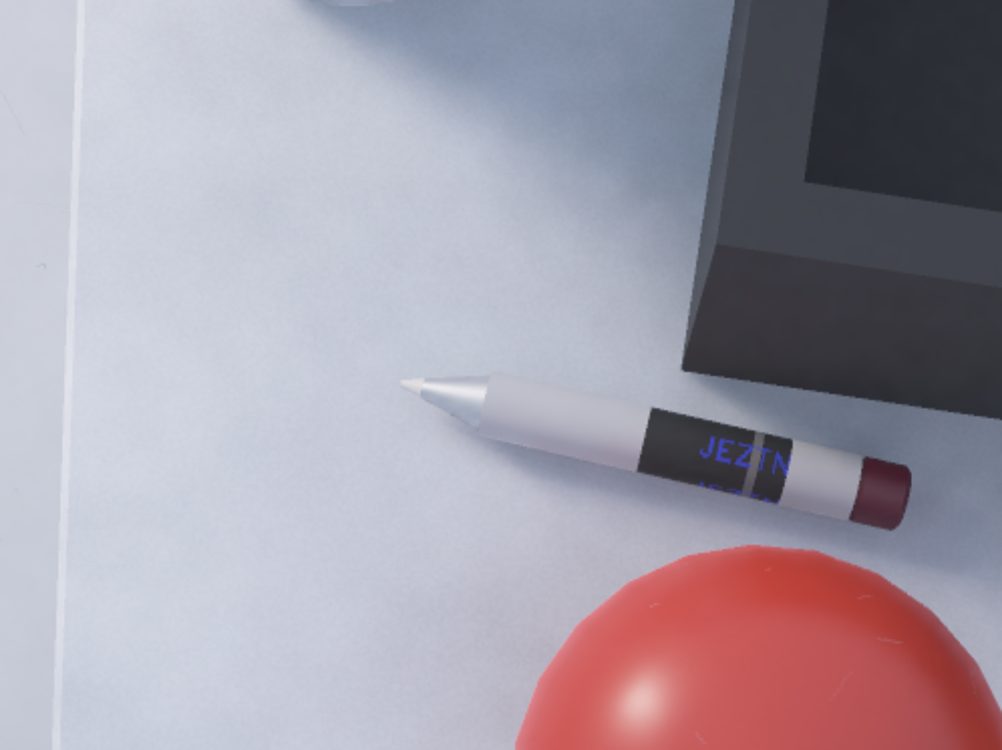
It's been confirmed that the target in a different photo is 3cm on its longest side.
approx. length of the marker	10cm
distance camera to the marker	32cm
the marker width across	1cm
